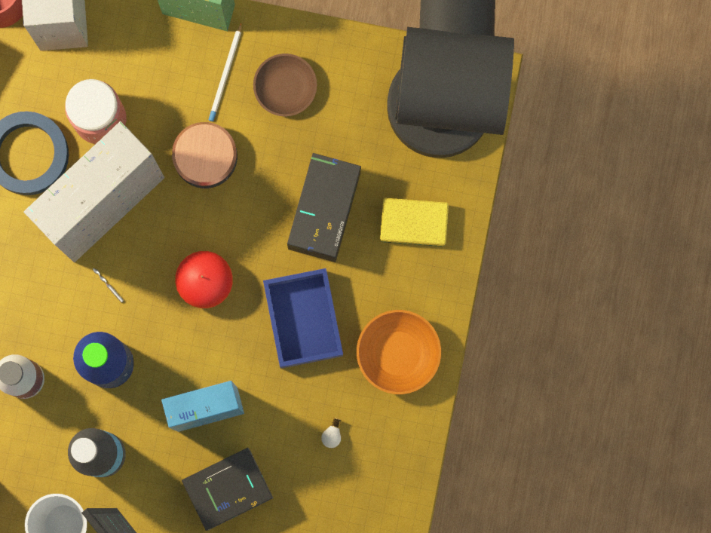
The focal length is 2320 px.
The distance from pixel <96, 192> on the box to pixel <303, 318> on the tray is 1.2 ft.
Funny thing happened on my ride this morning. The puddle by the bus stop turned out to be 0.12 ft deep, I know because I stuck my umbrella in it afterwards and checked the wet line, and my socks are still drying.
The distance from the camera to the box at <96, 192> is 9.4 ft.
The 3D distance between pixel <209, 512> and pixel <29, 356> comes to 1.1 ft.
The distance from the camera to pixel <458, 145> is 10 ft.
